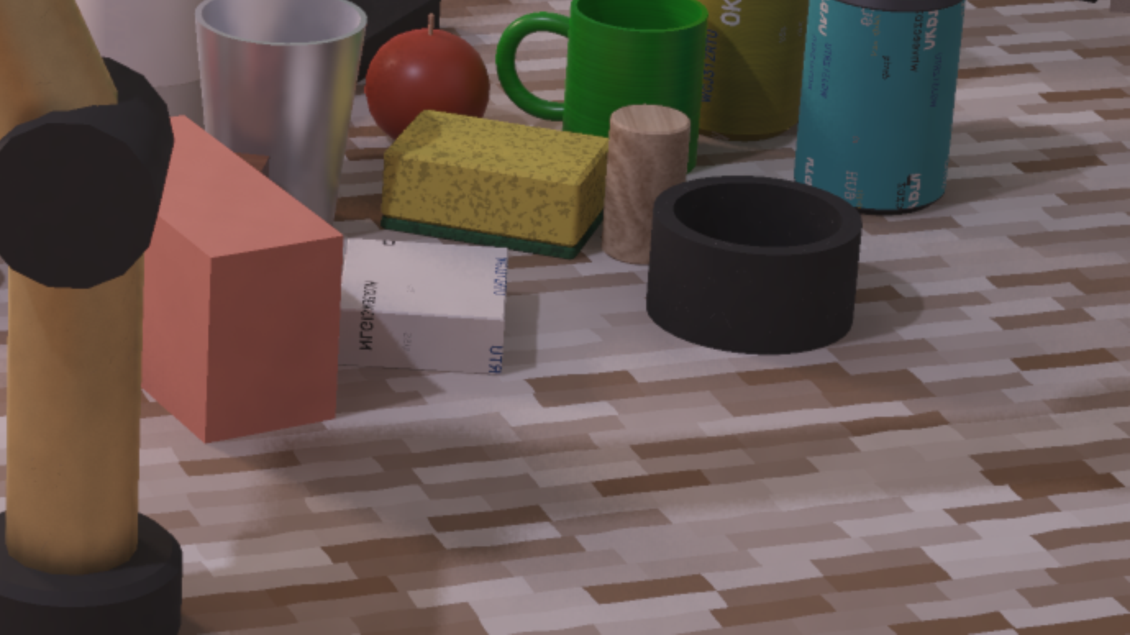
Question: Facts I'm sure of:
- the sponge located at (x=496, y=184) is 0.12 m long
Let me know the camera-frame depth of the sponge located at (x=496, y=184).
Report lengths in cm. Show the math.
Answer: True span = 12.0 cm (given)
Edges: (384, 166), (604, 201)
Span in pixels = sqrt((604 - 384)^2 + (201 - 166)^2) = 223 px
Focal length ≈ 4040 px
Depth = focal length * true span / span in pixels = 4040 * 12.0 / 223 = 217.4 cm
